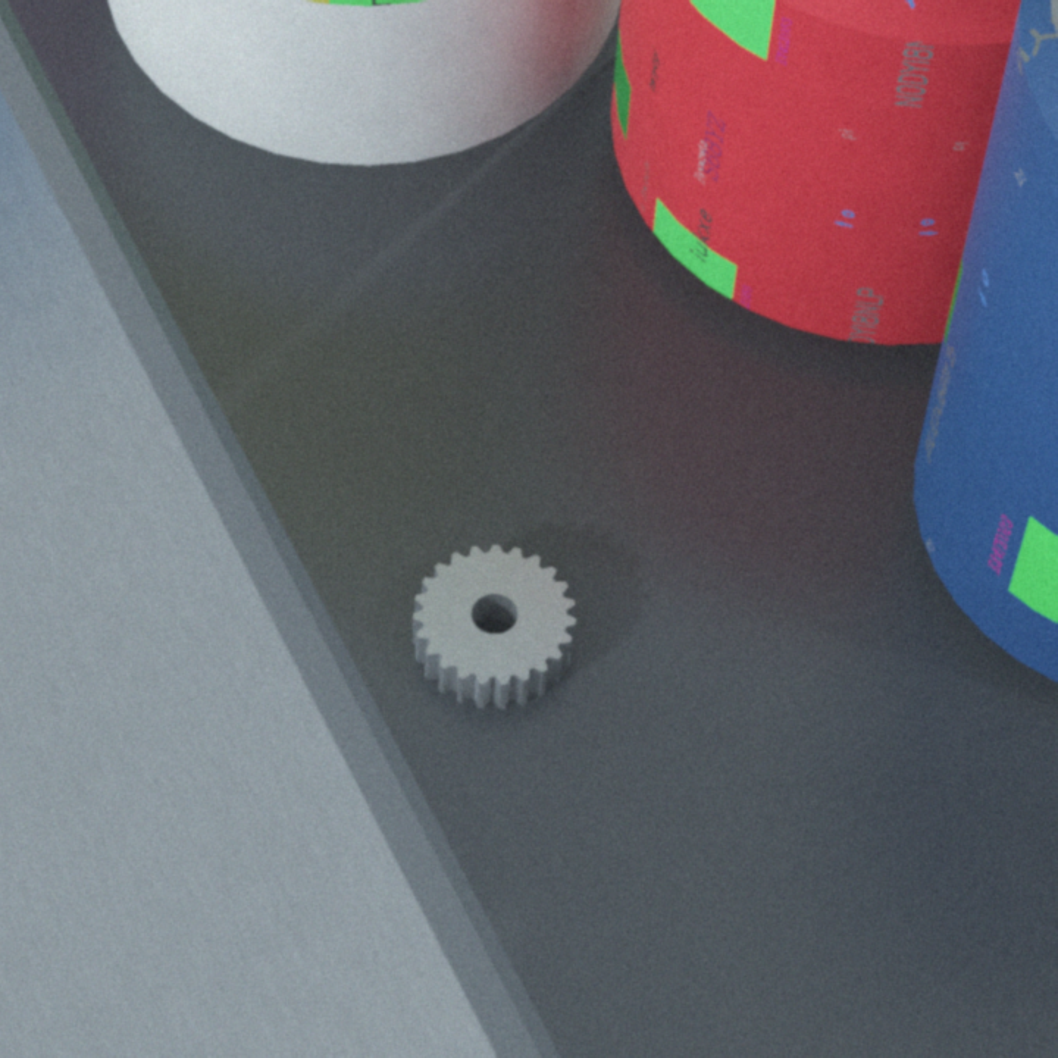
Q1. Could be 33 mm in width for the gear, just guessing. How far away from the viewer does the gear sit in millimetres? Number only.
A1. 551

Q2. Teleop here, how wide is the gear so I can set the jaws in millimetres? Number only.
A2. 24

